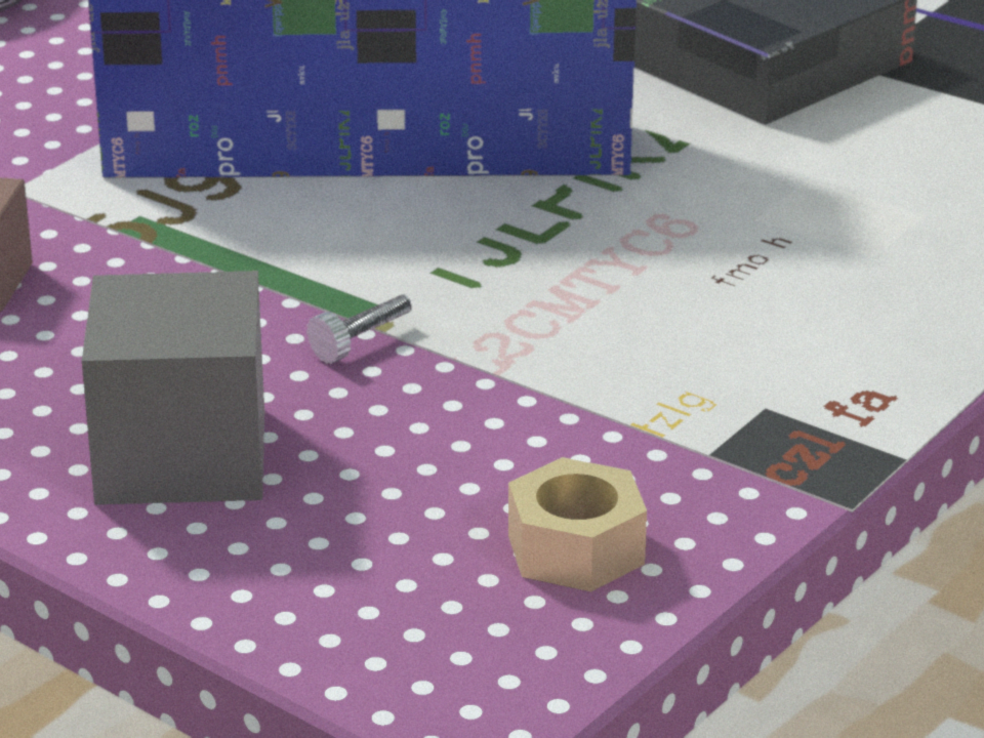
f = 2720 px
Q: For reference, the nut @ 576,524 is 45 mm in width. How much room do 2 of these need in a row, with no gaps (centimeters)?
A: 9 centimeters
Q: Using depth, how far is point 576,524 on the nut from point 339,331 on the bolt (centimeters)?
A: about 15.7 centimeters
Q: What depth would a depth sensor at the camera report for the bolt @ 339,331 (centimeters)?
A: about 100.3 centimeters
